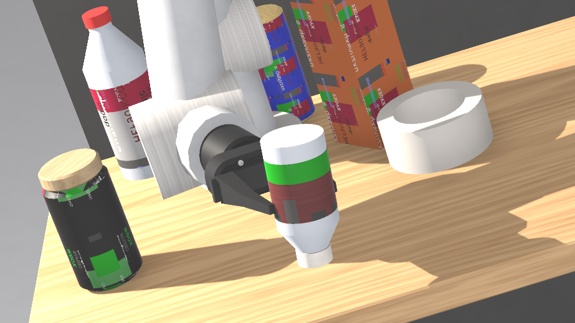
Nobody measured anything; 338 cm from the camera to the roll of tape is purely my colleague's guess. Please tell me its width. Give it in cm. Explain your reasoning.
Distance from the camera ≈ 165.5 cm
Endpoints: (383, 142), (487, 112)
Apparent size = √((487 - 383)² + (142 - 112)²) = 108 px
Focal length ≈ 1640 px
Actual size = distance from the camera × apparent size / focal length = 165.5 × 108 / 1640 = 10.9 cm
